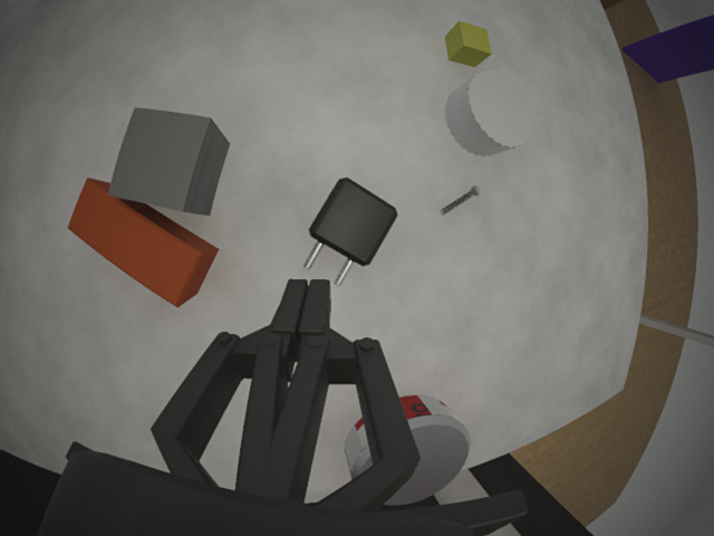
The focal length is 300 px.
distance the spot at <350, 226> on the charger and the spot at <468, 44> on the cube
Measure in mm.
144mm

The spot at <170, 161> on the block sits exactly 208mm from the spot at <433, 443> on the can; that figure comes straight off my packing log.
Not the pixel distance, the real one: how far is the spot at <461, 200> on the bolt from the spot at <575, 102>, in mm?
177mm

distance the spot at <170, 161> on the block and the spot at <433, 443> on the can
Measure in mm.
208mm

